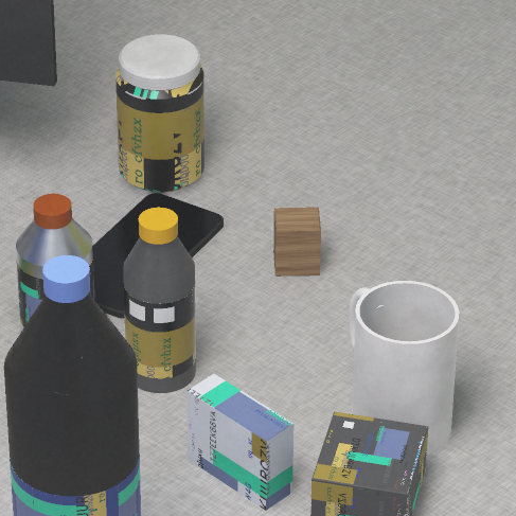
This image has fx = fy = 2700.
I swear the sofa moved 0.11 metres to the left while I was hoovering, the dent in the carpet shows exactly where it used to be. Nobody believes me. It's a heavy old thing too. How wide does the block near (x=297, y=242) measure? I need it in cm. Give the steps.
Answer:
Depth ≈ 221.2 cm
Opposite edges: (273, 242), (320, 242)
Apparent size = 320 − 273 = 47 px
Real size = depth × apparent size / focal length = 221.2 × 47 / 2700 = 3.9 cm
